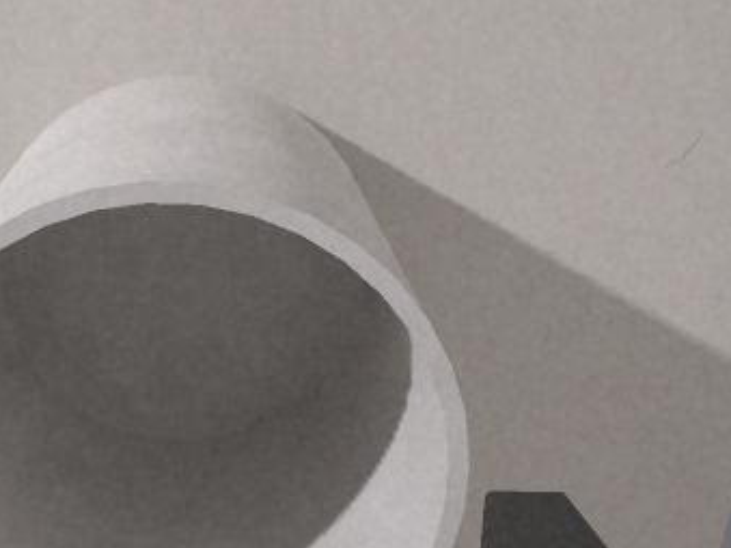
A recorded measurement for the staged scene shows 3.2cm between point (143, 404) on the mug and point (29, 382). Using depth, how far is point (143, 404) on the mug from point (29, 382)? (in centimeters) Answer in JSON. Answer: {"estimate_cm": 3.2}
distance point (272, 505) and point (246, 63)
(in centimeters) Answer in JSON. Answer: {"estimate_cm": 10.8}
